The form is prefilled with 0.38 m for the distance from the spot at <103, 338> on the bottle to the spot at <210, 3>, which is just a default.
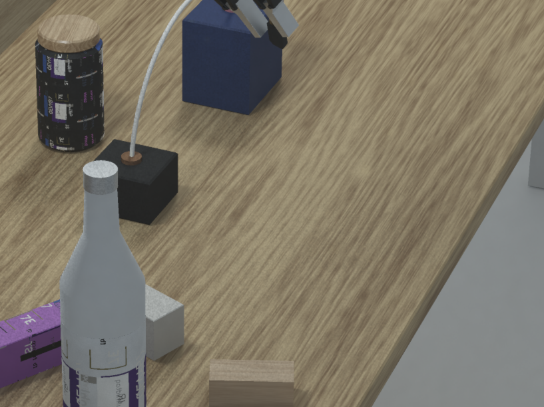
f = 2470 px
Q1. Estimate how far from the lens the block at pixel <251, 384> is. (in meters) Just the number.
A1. 2.33

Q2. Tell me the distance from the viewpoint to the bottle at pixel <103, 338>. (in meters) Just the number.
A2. 2.17

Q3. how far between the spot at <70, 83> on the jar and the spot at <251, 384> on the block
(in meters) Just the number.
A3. 0.52

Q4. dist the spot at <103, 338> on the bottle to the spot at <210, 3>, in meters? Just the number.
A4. 0.76

